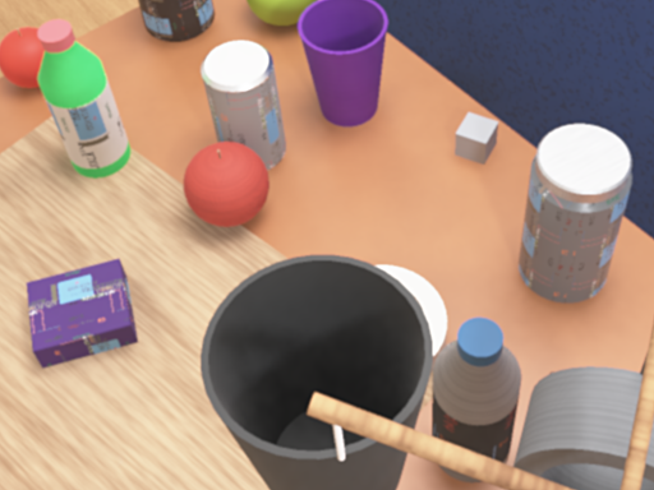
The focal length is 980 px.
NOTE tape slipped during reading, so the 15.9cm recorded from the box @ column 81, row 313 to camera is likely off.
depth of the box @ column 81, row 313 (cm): 83.7
